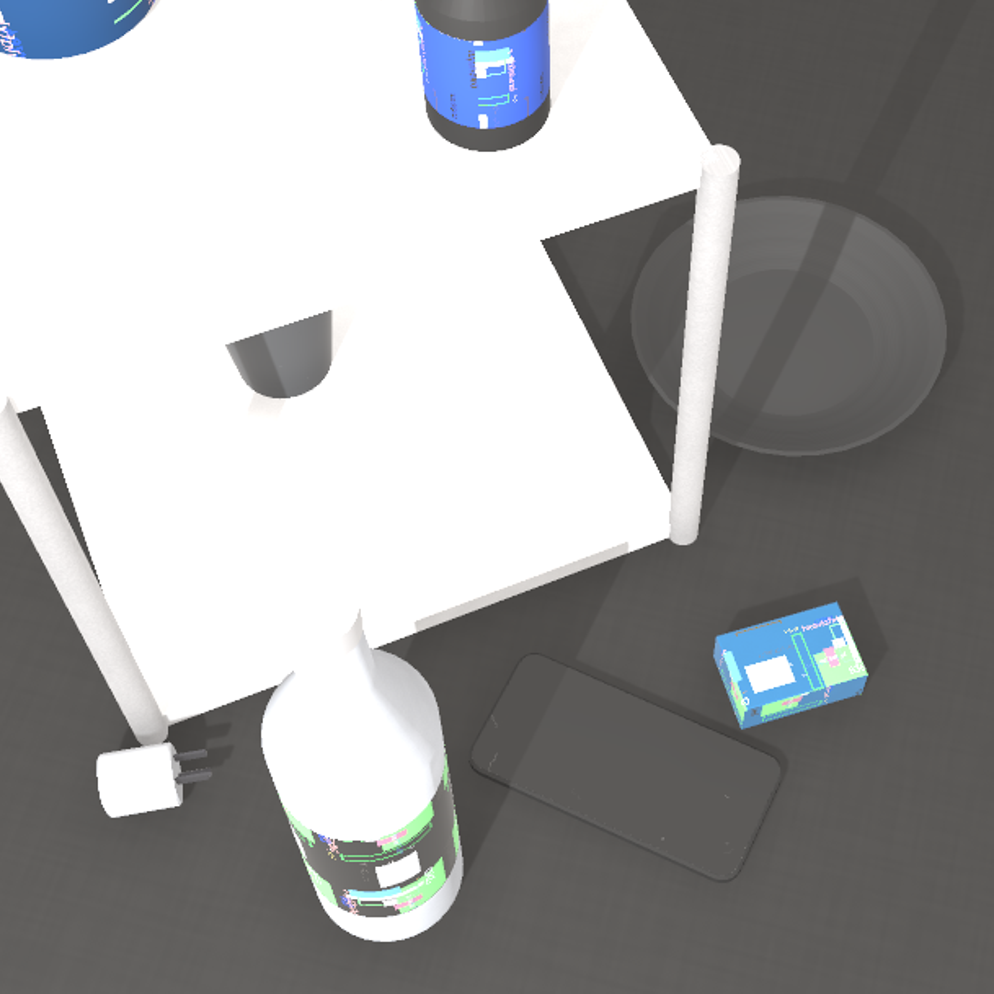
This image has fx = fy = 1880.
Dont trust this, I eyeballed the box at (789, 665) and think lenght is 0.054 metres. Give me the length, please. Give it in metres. roughly 0.073 metres
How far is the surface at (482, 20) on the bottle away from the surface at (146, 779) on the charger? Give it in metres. roughly 0.442 metres
